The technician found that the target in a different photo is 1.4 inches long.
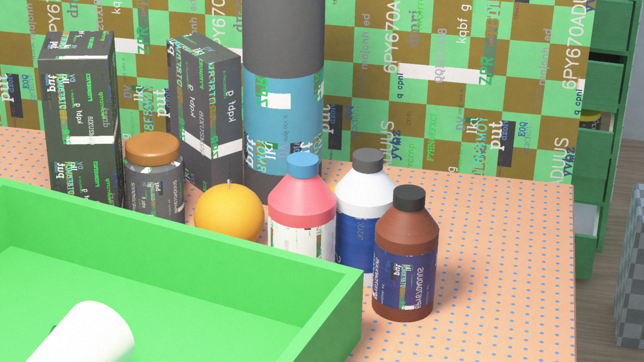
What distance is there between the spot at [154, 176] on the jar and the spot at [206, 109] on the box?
About 4.4 inches.

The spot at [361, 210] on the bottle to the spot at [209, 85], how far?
About 9.4 inches.

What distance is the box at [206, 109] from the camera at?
About 49 inches.

